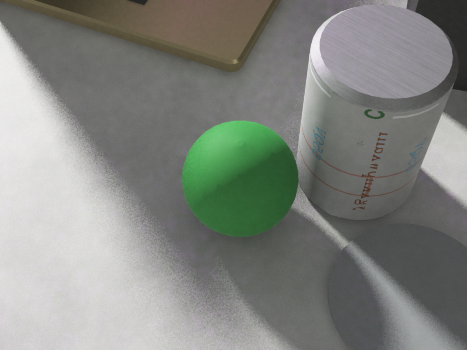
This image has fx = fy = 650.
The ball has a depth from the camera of 34.1 centimeters.
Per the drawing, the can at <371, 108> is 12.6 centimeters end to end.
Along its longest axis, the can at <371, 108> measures 12.6 centimeters.
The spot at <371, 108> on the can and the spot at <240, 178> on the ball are 7.7 centimeters apart.
